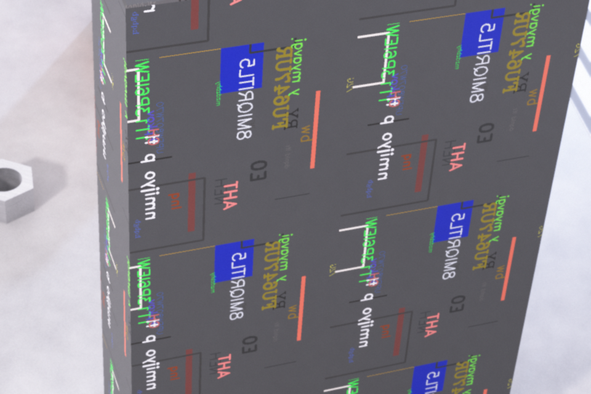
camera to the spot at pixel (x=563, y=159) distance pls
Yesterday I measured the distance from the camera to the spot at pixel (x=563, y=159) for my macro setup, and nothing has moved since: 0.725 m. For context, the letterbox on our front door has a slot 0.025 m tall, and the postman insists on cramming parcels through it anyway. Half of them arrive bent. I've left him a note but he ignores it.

0.725 m

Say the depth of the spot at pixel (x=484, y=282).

0.538 m

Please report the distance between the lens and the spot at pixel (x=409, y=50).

0.464 m

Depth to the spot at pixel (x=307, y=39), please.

0.449 m

